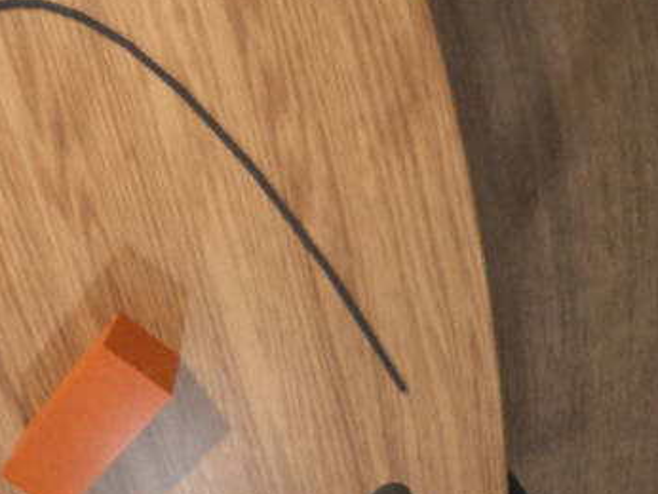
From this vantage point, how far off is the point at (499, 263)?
Close to 1108mm.
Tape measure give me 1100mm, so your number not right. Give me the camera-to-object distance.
That's given as 1100mm.
